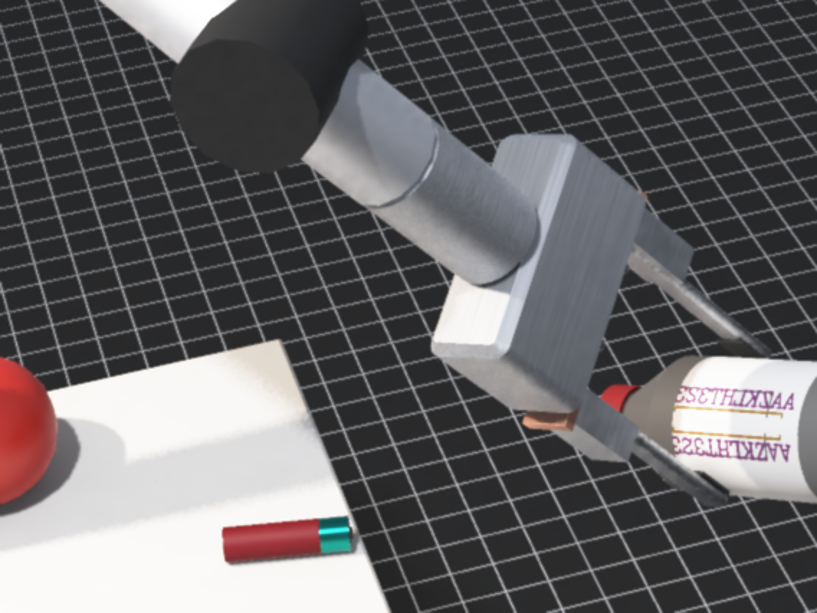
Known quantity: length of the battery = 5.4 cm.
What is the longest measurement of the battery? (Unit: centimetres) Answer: 5.4
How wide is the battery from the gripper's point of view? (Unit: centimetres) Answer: 1.5
